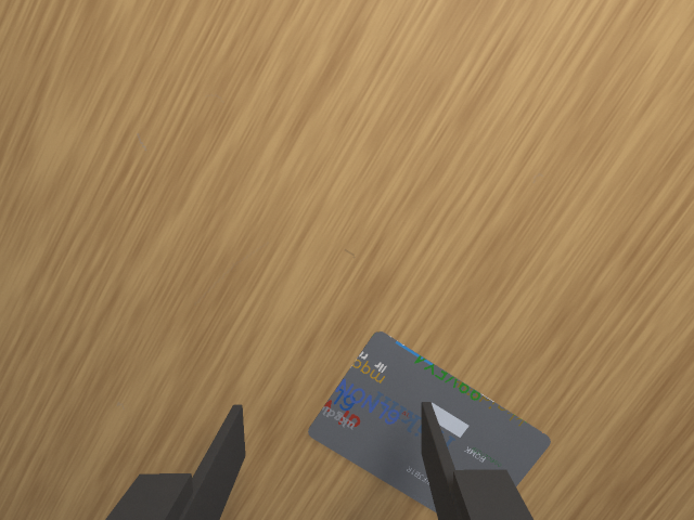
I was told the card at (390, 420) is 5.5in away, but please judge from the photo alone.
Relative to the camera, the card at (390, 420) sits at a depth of 7.2in.
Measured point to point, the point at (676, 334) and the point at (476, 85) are 4.9in apart.
